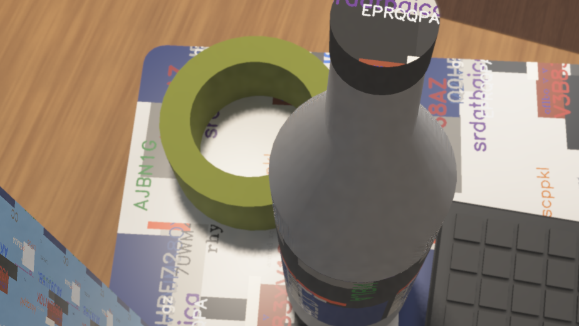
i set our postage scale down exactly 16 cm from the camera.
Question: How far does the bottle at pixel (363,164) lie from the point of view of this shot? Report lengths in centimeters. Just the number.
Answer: 27.5

